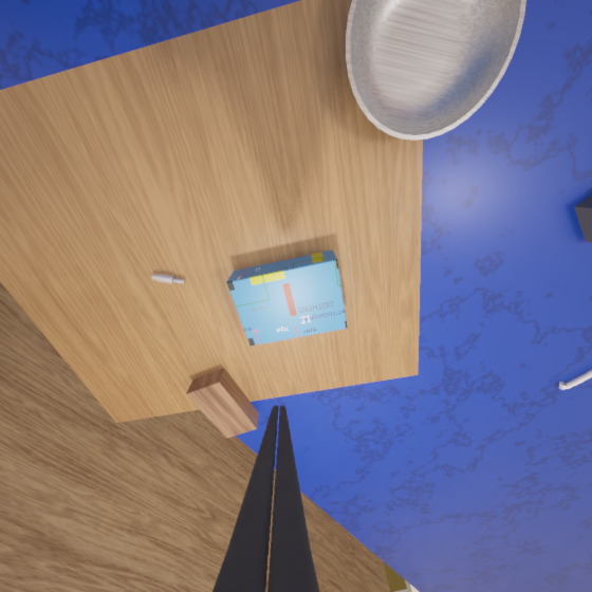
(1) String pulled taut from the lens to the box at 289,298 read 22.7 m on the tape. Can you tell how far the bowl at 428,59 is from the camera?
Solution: 17.4 centimeters
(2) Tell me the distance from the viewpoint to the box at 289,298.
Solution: That 22.7 m doesn't fit this picture. I'd estimate 22.7 centimeters.
